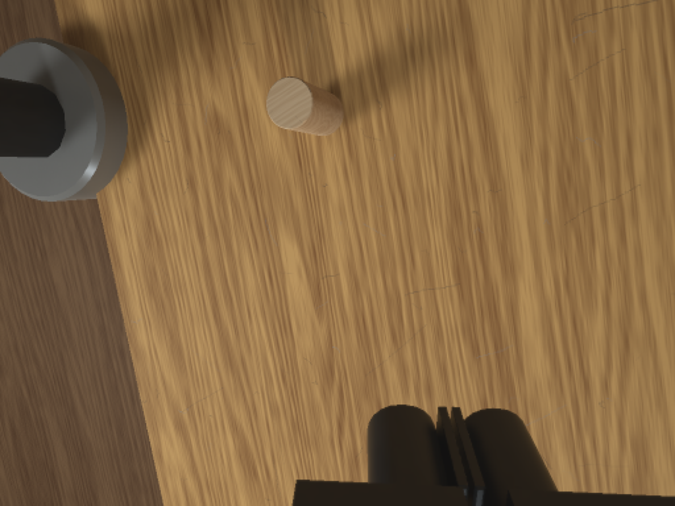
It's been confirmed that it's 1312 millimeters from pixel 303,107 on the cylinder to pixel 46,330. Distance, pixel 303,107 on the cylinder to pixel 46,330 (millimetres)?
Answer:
1312 millimeters.
